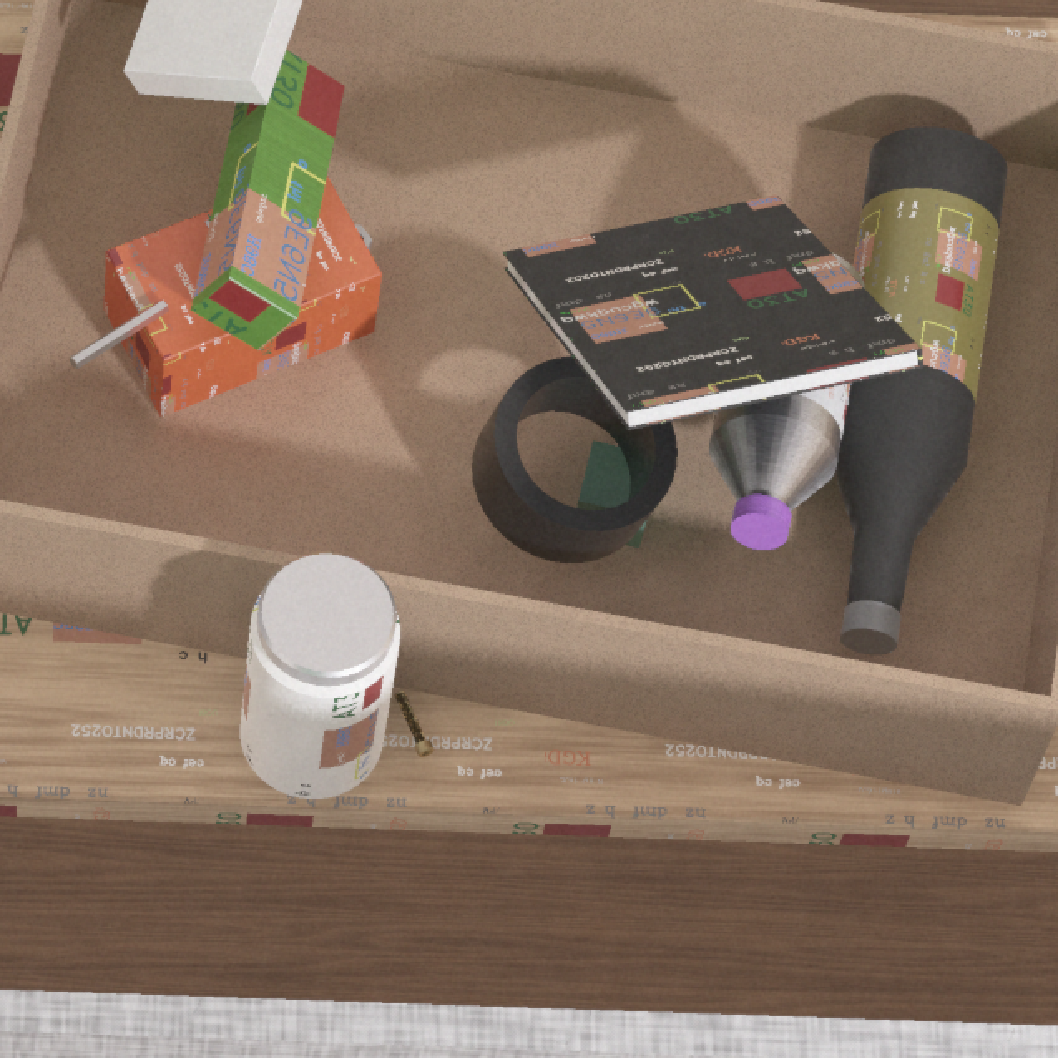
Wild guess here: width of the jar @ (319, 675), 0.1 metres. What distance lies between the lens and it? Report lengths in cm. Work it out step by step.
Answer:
Physical size ≈ 7.4 cm
Edge pixels: (247, 666), (390, 684)
Size in the image = √((390 - 247)² + (684 - 666)²) = 144 px
Focal length ≈ 5080 px
Distance = focal length · physical size / size in the image = 5080 · 7.4 / 144 = 261.1 cm
